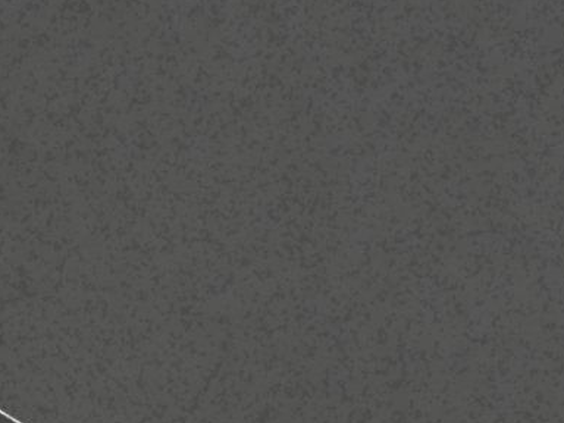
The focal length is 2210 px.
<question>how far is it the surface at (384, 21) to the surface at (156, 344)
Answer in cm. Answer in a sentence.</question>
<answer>That's roughly 9.1 cm.</answer>
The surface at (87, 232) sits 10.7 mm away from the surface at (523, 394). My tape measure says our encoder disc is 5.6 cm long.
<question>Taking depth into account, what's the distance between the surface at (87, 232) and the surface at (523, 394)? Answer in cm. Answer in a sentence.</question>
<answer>About 10.7 cm, going by the photo. Is 10.7 mm a typo?</answer>
